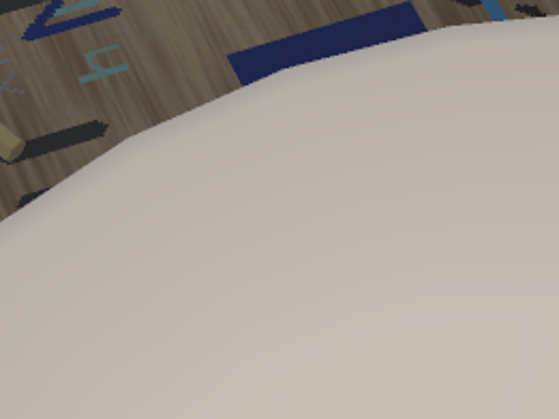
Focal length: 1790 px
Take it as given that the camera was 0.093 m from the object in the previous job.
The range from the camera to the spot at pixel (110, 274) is 0.206 m.
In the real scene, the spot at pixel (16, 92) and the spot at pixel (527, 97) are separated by 0.067 m, point to point.
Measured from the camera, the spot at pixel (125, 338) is 0.205 m away.
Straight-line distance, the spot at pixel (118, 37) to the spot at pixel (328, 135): 0.042 m.
